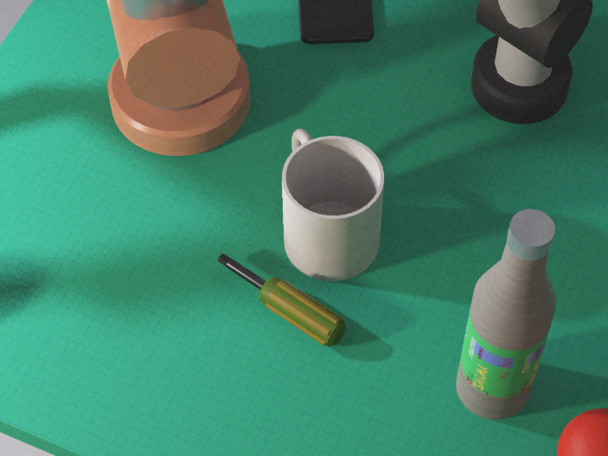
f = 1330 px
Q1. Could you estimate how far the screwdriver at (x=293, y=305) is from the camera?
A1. The camera sees the screwdriver at (x=293, y=305) at a depth of 43 in.

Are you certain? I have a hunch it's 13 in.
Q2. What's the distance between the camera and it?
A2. The depth at the screwdriver at (x=293, y=305) is 43 in.

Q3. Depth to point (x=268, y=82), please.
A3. In camera coordinates, point (x=268, y=82) has a depth of 50 in.

